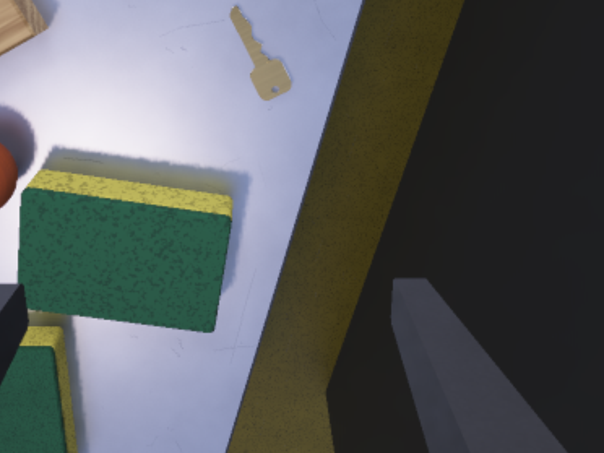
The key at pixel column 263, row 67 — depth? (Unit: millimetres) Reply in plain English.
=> 373mm.
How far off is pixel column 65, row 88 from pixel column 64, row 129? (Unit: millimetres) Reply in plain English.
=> I get 23mm.
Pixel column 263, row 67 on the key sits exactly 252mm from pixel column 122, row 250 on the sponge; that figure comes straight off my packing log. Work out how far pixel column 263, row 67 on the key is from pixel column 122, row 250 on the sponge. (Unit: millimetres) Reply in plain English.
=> Straight line: 252mm.
